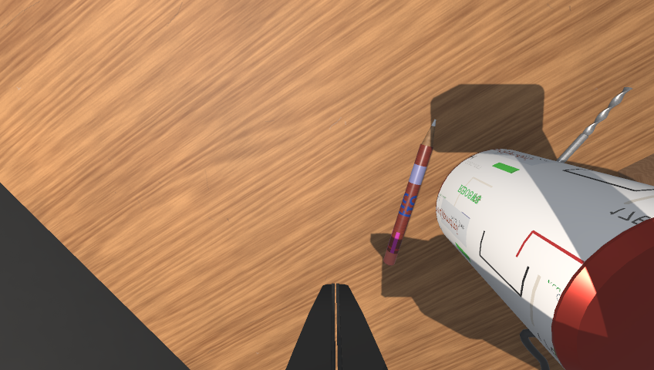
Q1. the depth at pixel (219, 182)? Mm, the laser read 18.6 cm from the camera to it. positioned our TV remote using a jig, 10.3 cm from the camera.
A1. 18.6 cm

